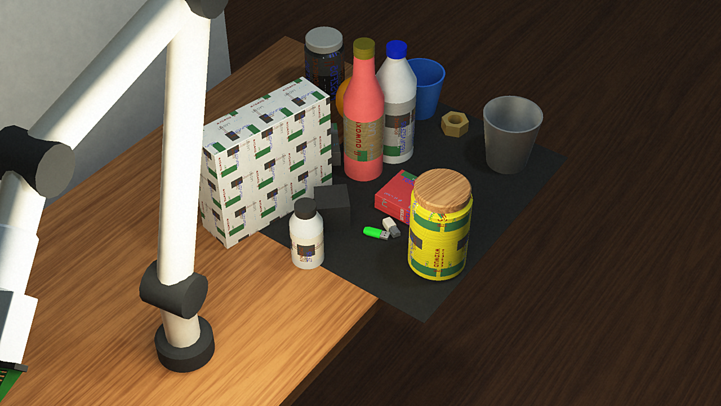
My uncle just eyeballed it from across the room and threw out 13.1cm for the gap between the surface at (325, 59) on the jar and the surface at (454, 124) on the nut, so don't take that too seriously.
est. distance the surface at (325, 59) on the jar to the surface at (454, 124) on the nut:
23.3cm.
